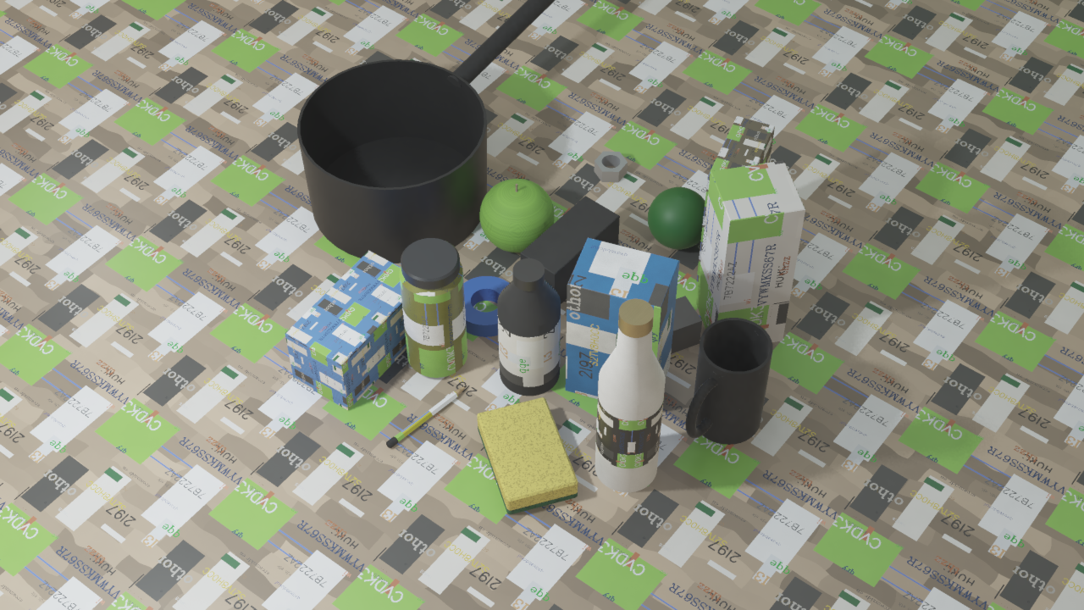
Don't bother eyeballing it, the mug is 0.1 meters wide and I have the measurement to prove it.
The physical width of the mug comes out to 0.1 meters.
